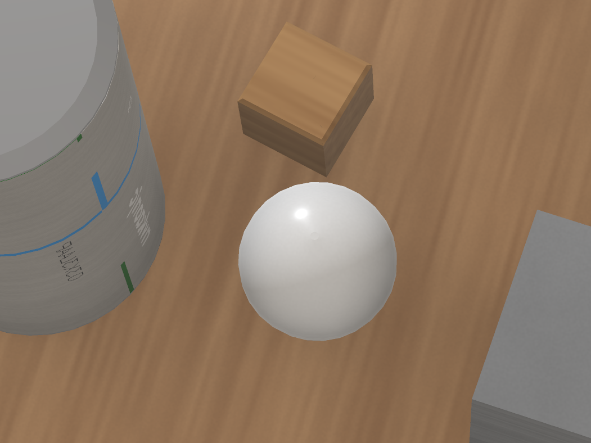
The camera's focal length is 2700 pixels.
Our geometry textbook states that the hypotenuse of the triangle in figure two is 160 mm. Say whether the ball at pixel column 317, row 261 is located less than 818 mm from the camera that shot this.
yes
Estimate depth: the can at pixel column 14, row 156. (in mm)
583
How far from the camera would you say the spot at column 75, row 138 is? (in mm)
587
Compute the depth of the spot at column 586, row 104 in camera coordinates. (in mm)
710
